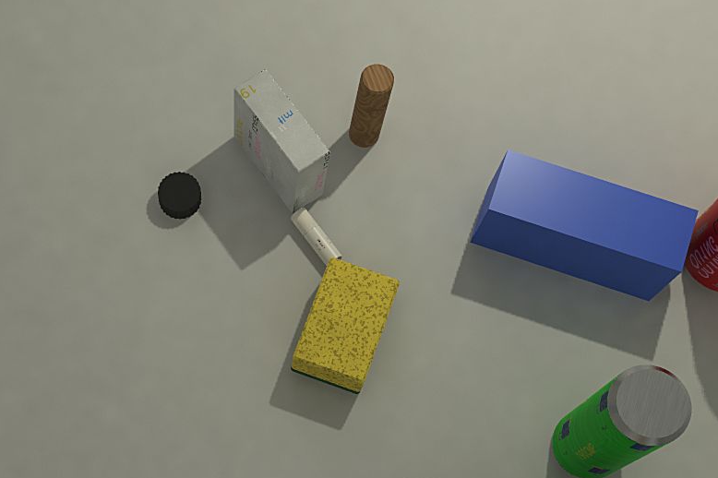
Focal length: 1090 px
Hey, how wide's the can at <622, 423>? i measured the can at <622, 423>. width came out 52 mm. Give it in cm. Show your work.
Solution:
True size = 5.2 cm (given)
There's nothing to calculate: the width is 5.2 cm.
